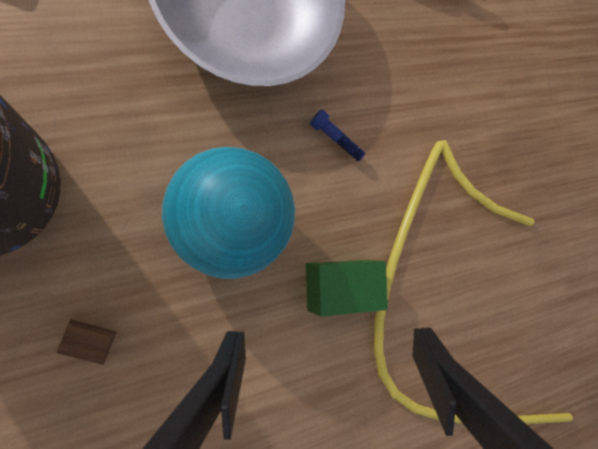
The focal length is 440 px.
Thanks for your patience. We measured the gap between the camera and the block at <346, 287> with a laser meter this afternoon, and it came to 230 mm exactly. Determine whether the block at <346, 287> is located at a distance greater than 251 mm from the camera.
Nope.

